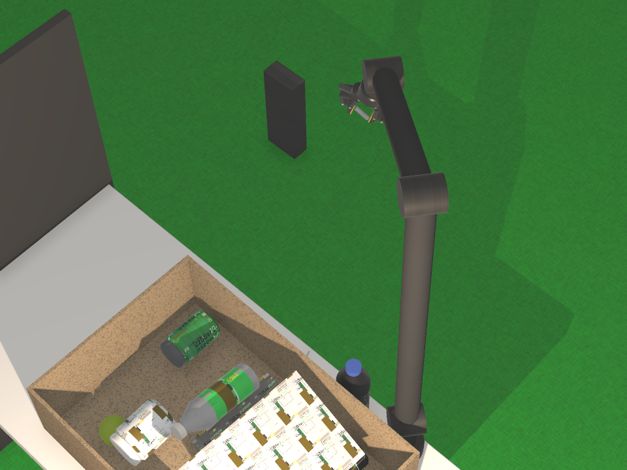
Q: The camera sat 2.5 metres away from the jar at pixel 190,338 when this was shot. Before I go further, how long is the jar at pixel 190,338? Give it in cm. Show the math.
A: Distance from the camera = 250.0 cm (your figure)
Opposite edges: (167, 358), (213, 318)
Span in pixels = sqrt((213 - 167)^2 + (358 - 318)^2) = 61 px
Focal length: about 1250 px
Actual span = distance from the camera * span in pixels / focal length = 250.0 * 61 / 1250 = 12.2 cm
